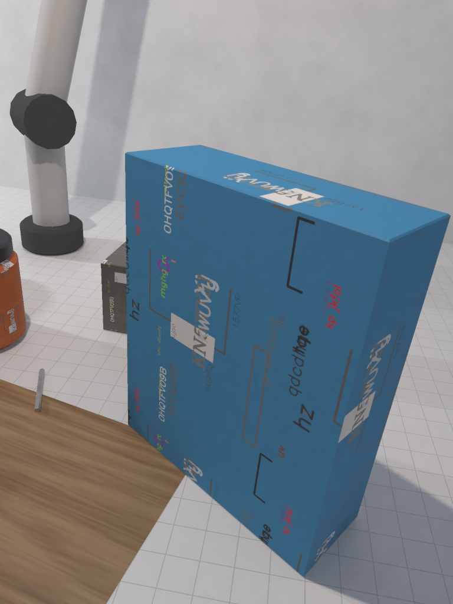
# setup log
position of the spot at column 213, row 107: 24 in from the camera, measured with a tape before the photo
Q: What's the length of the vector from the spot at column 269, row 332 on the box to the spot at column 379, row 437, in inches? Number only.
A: 3.1
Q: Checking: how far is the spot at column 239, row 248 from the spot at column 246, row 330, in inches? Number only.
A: 1.3
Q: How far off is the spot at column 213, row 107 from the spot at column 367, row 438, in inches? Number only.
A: 20
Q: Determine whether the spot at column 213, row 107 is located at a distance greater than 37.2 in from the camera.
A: No
